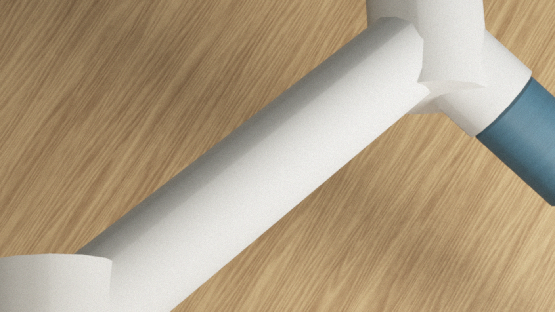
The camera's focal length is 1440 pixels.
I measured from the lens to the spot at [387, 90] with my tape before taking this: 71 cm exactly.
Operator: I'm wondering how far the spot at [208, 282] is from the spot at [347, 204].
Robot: In the real scene, the spot at [347, 204] and the spot at [208, 282] are separated by 10.6 cm, point to point.
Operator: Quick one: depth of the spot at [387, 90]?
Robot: Relative to the camera, the spot at [387, 90] sits at a depth of 71 cm.
